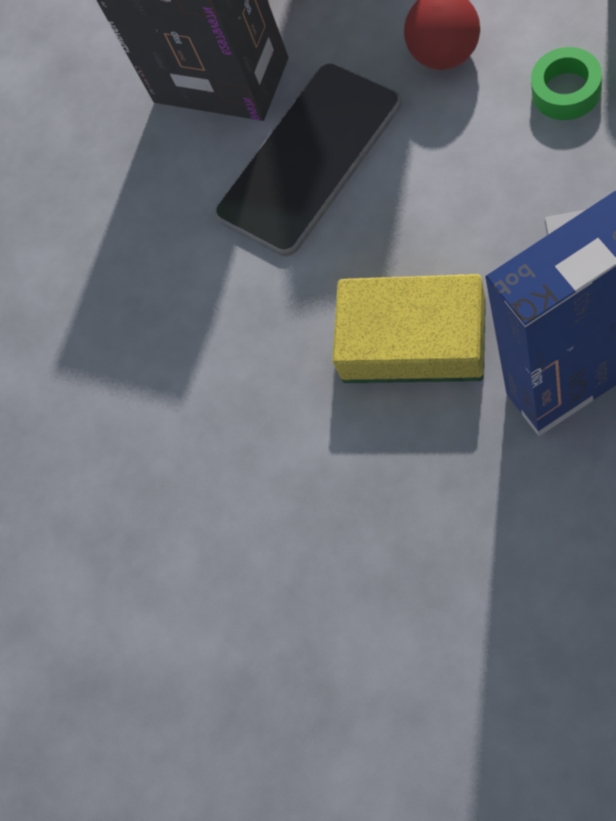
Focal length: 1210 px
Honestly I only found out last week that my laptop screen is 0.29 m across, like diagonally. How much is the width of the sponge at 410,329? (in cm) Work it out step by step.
Distance: about 82.5 cm
Opposite edges: (408, 277), (409, 382)
Size in the image = sqrt((409 - 408)^2 + (382 - 277)^2) = 105 px
Actual size = distance * size in the image / focal length = 82.5 * 105 / 1210 = 7.2 cm
